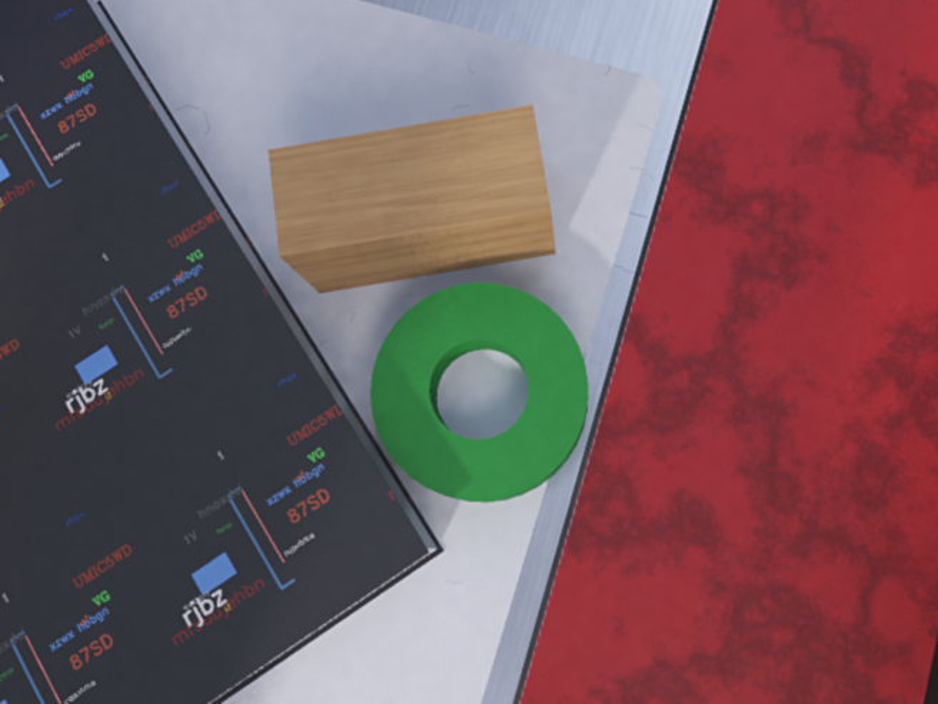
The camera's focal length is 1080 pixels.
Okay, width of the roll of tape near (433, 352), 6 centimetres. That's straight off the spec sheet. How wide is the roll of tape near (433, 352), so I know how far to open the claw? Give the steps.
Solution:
Physical size ≈ 6.0 cm (as stated)
Answer: 6.0 cm
